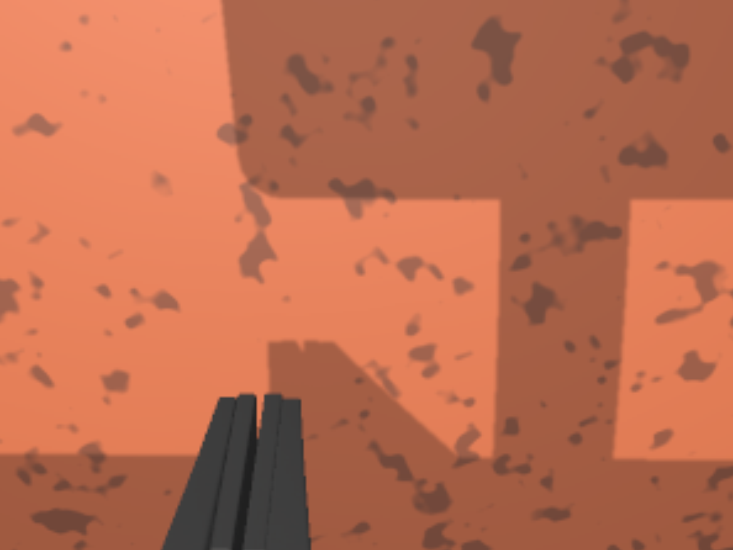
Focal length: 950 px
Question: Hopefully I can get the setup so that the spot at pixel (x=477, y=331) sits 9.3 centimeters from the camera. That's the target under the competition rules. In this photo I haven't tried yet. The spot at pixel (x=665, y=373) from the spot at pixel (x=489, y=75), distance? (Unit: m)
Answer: 0.058 m.

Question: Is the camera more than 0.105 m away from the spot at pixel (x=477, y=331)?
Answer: Yep.

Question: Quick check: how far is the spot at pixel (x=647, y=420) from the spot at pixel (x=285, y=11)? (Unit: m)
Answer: 0.089 m.

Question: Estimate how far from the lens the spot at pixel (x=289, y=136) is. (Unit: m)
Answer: 0.136 m.

